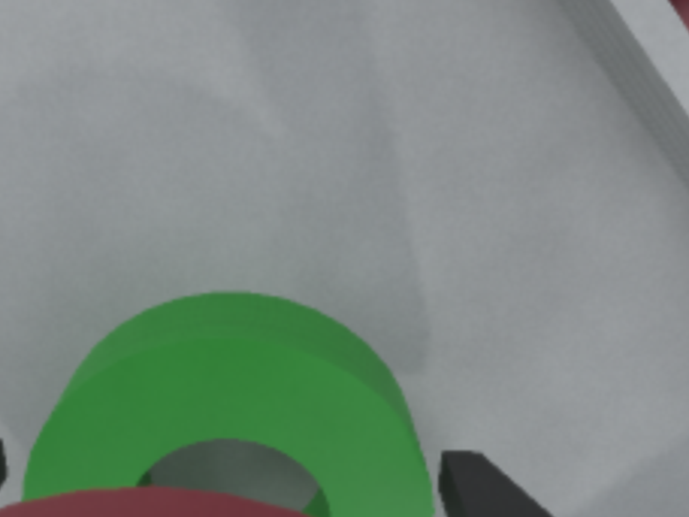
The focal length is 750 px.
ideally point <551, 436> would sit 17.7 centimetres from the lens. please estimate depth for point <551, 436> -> It's roughly 13.3 centimetres from the lens.
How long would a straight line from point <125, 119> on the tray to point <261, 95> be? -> 2 centimetres
